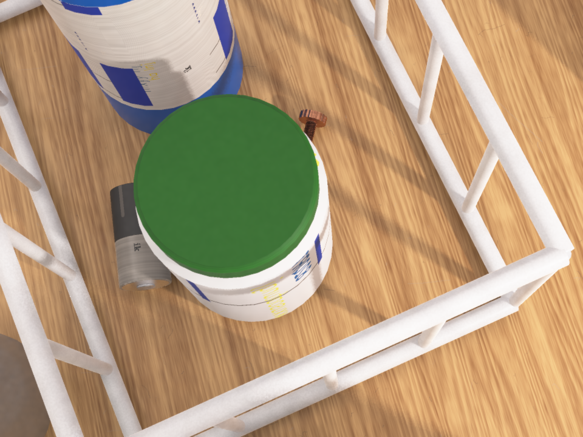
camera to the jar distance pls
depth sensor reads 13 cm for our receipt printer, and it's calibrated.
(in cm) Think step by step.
Actual size ≈ 7.7 cm
Endpoints: (170, 271), (309, 139)
Apparent size = √((309 - 170)² + (271 - 139)²) = 192 px
Focal length ≈ 960 px
Distance = focal length · actual size / apparent size = 960 · 7.7 / 192 = 38.5 cm
